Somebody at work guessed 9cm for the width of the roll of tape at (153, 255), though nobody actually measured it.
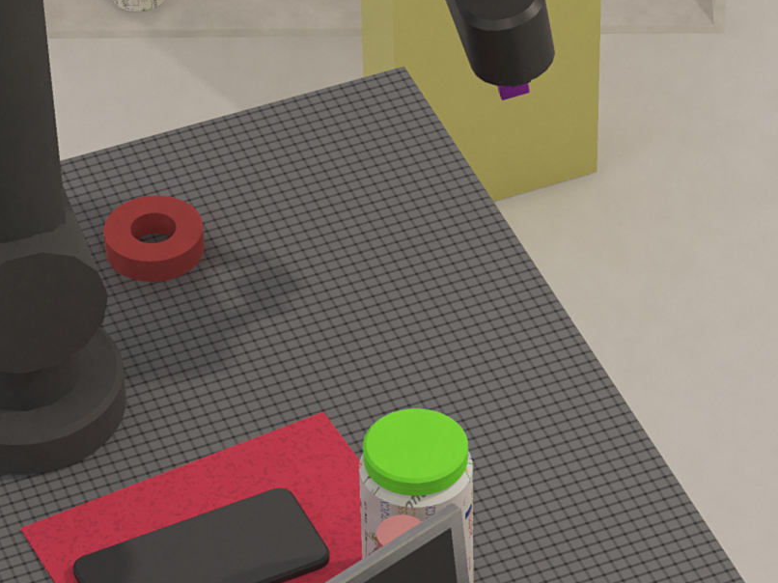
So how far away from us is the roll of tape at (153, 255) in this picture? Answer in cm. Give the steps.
Real size ≈ 6.8 cm
Opposite edges: (104, 242), (202, 234)
Size in pixels = √((202 - 104)² + (242 - 234)²) = 98 px
Focal length ≈ 3690 px
Depth = focal length · real size / size in pixels = 3690 · 6.8 / 98 = 256.0 cm
